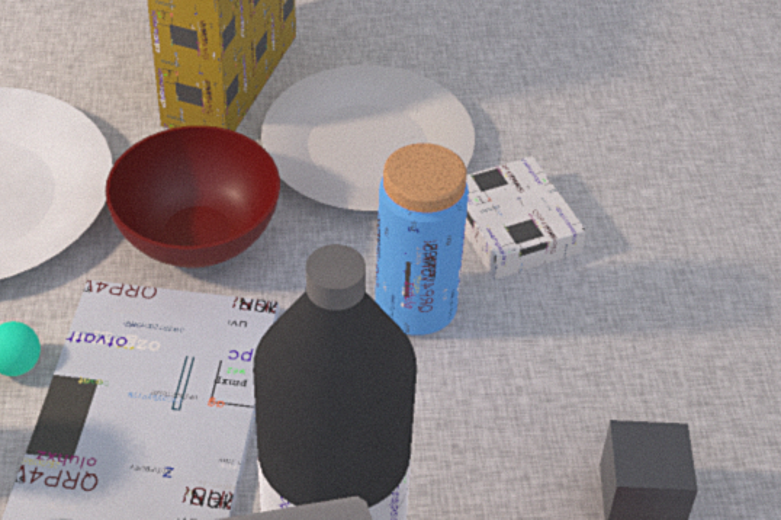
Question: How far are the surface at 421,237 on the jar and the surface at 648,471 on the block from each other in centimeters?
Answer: 21.7

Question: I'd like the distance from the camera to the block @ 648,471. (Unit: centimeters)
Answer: 93.5

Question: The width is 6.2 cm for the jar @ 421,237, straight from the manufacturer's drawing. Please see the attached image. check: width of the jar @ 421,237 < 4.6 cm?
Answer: No.

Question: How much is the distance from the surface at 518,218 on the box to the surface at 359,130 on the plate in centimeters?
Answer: 18.2

